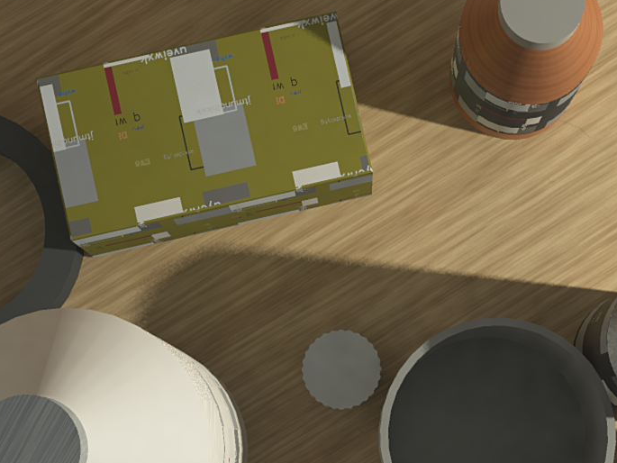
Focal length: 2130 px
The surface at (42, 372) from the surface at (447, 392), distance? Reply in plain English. Roughly 29.8 centimeters in a straight line.
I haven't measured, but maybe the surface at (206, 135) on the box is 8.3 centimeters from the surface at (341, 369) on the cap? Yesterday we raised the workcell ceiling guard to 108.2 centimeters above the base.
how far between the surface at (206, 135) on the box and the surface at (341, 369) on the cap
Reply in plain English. About 11.8 centimeters, straight-line.
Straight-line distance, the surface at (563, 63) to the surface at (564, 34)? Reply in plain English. I get 3.1 centimeters.
